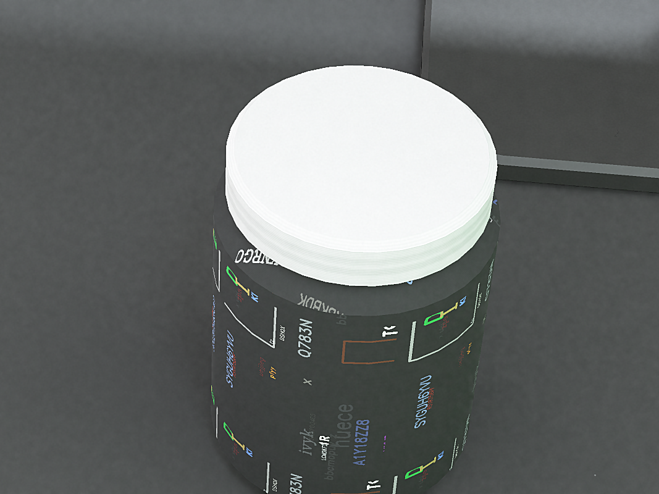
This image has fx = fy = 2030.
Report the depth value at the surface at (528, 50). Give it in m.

Estimated at 0.642 m.

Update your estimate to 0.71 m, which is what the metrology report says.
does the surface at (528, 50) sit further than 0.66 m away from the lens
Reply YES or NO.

YES

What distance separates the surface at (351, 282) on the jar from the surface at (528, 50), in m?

Straight line: 0.226 m.

